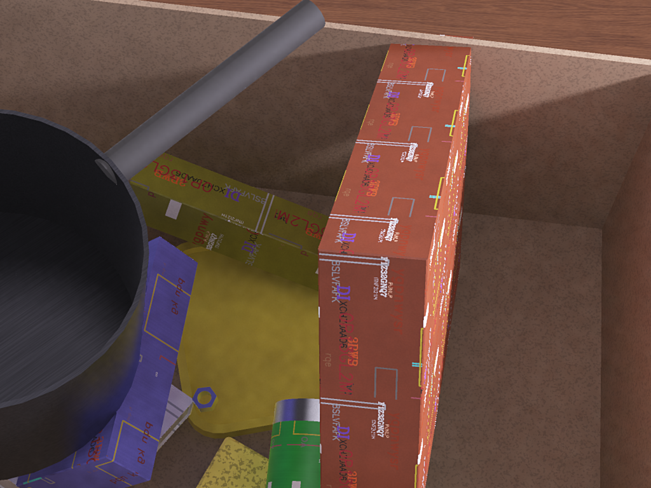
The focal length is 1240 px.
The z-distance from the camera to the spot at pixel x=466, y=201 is 1.037 m.
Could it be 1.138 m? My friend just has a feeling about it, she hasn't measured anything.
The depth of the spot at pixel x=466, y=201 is 1.037 m.
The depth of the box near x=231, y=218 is 0.952 m.
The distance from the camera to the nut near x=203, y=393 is 0.924 m.
